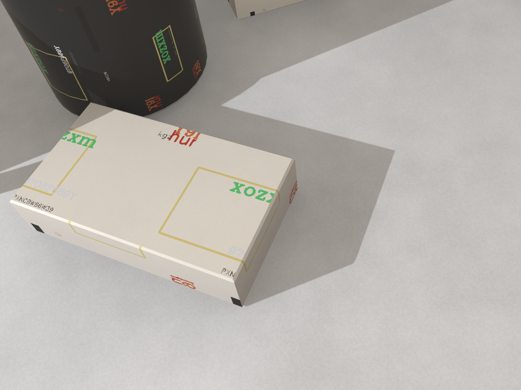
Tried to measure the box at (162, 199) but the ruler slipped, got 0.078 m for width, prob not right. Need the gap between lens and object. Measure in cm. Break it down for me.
Real size ≈ 5.5 cm
Opposite edges: (127, 264), (179, 127)
Size in pixels = √((179 - 127)² + (264 - 127)²) = 147 px
Focal length ≈ 550 px
Distance = focal length · real size / size in pixels = 550 · 5.5 / 147 = 20.6 cm
